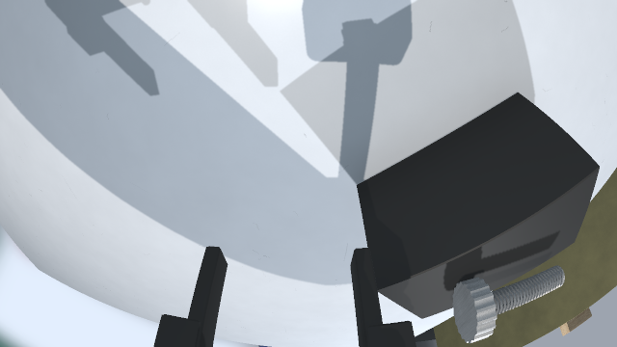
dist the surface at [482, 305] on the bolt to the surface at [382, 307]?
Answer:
31 centimetres.
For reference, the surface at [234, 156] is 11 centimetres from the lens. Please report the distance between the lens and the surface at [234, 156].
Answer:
11 centimetres.
